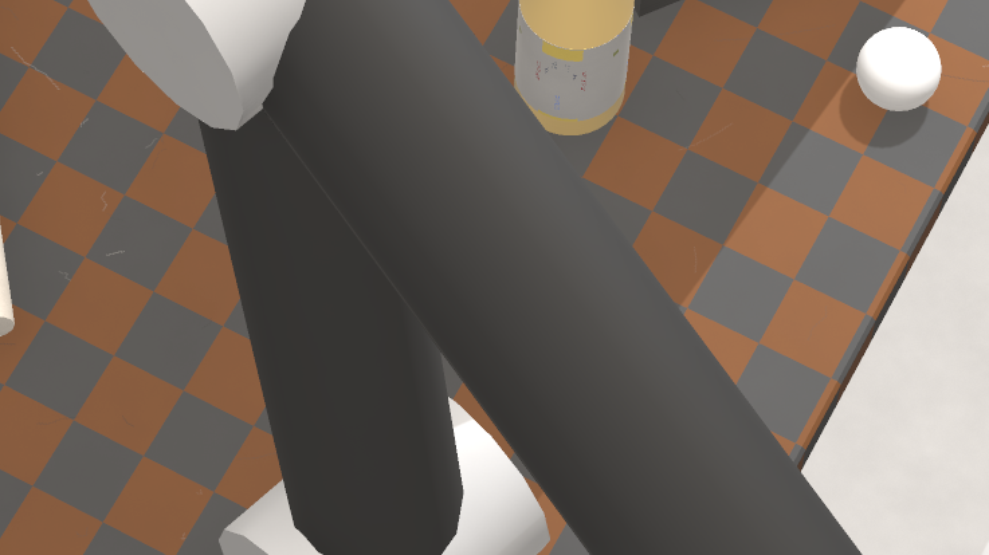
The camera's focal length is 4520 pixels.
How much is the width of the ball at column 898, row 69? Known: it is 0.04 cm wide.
Roughly 0.04 m. The 0.04 cm figure must have the wrong number or unit.
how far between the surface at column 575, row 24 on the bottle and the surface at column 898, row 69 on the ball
~0.17 m
